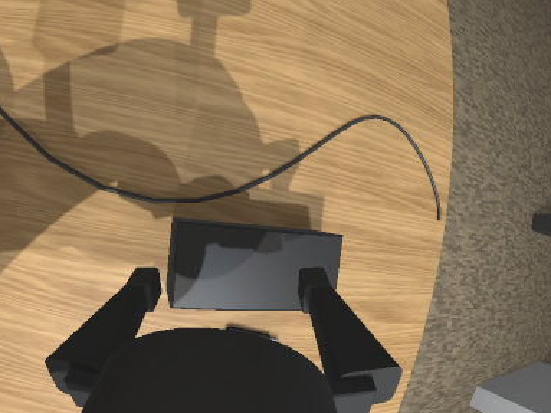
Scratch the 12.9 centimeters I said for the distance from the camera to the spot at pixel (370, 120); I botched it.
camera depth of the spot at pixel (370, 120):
25.2 centimeters
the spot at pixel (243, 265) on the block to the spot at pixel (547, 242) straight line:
214.8 centimeters
